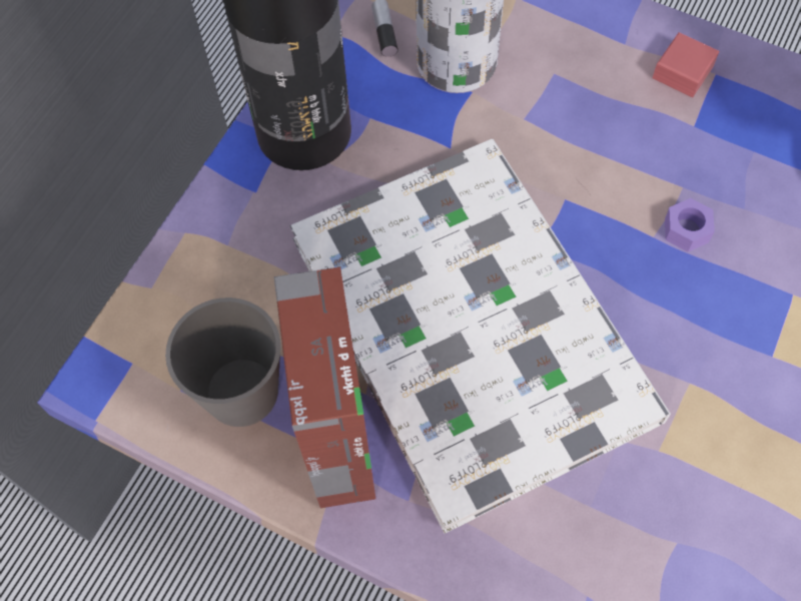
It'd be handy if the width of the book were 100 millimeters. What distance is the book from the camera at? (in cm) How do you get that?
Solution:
True size: about 17.1 cm
Edges: (367, 381), (578, 272)
Size in pixels = sqrt((578 - 367)^2 + (381 - 272)^2) = 237 px
Focal length: about 1030 px
Distance = focal length * true size / size in pixels = 1030 * 17.1 / 237 = 74.3 cm
